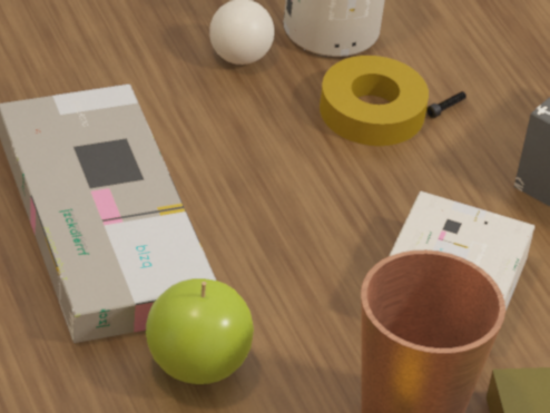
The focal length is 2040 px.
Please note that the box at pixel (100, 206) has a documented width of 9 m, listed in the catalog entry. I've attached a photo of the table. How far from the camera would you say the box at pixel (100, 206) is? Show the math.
9 m can't be right, so I'll go by the picture.
Physical size ~ 9.0 cm
Edge pixels: (34, 230), (171, 180)
Apparent size = sqrt((171 - 34)**2 + (230 - 180)**2) = 146 px
Distance from the camera = focal length * physical size / apparent size = 2040 * 9.0 / 146 = 125.8 cm
